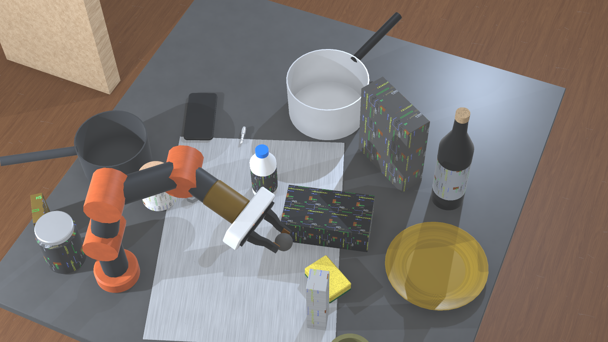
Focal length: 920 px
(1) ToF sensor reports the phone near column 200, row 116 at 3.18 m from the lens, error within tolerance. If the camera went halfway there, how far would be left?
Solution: 1.59 m
